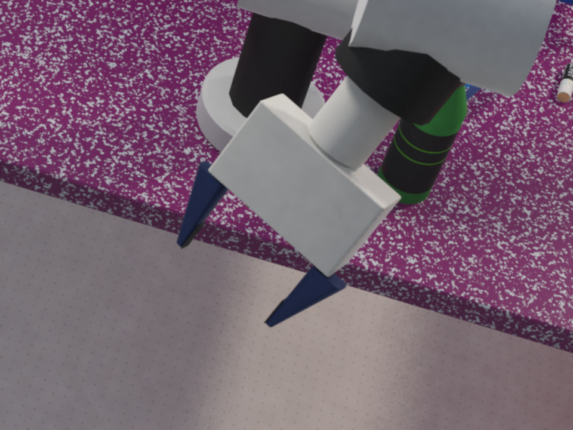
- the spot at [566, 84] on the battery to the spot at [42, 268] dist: 97 cm.
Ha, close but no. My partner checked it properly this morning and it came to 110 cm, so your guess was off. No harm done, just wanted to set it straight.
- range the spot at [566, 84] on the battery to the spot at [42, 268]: 110 cm.
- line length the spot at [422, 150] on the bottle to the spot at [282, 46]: 19 cm.
